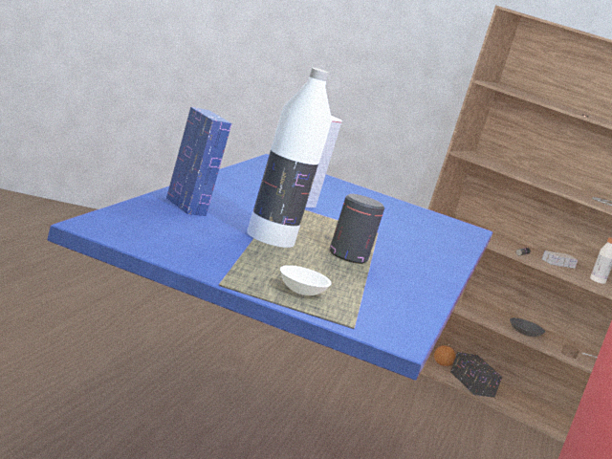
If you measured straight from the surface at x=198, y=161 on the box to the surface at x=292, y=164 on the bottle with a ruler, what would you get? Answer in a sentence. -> A straight line from the surface at x=198, y=161 on the box to the surface at x=292, y=164 on the bottle would be 0.2 metres long.
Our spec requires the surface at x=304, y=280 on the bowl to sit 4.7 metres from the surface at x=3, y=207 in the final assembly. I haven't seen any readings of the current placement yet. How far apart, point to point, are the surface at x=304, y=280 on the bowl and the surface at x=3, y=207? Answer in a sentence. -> Going straight from the surface at x=304, y=280 on the bowl to the surface at x=3, y=207 covers 2.5 metres.
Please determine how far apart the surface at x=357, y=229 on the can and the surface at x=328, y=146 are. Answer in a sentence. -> The direct distance between the surface at x=357, y=229 on the can and the surface at x=328, y=146 works out to 0.4 metres.
